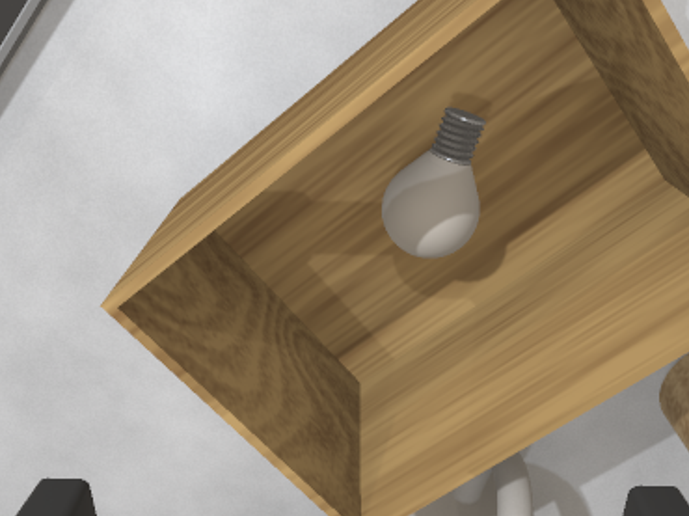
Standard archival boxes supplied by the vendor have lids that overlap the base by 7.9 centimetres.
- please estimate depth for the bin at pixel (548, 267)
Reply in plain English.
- Estimated at 20.6 centimetres.
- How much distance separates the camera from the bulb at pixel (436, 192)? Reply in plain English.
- Looks like 17.7 centimetres.
